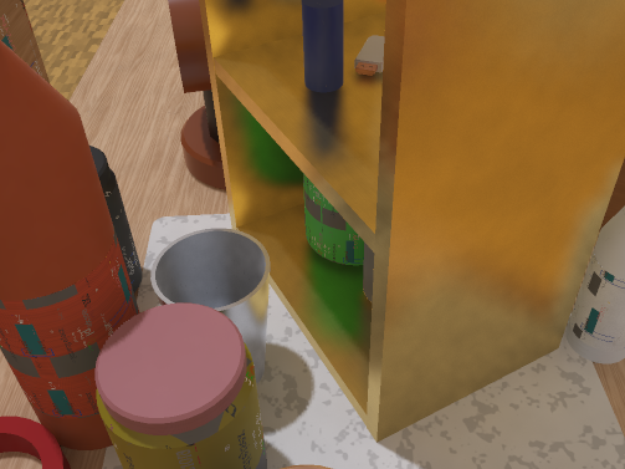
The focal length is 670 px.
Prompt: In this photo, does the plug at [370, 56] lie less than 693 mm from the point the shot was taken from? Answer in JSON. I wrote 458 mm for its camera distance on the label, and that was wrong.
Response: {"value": true}

